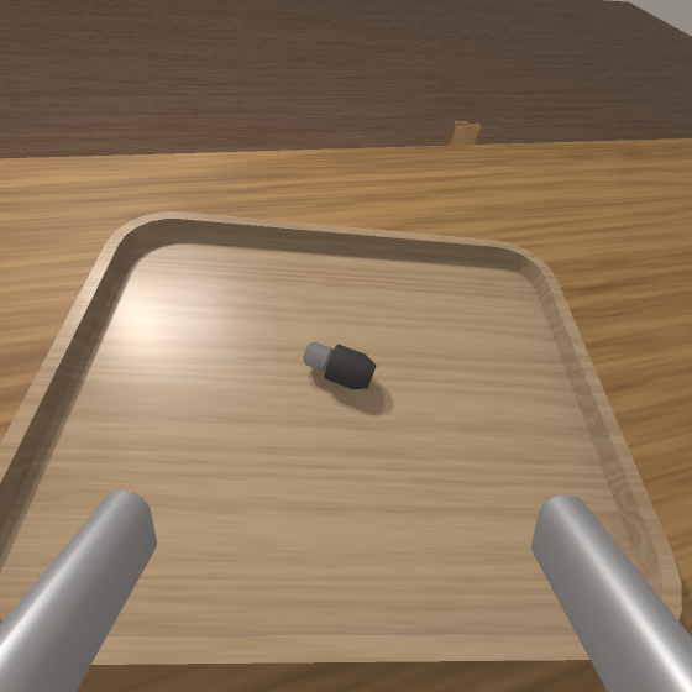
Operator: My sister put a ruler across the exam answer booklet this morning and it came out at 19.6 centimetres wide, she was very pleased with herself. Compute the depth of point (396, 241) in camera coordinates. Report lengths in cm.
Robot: Approximately 26.2 centimetres
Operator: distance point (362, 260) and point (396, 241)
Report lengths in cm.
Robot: Approximately 2.6 centimetres
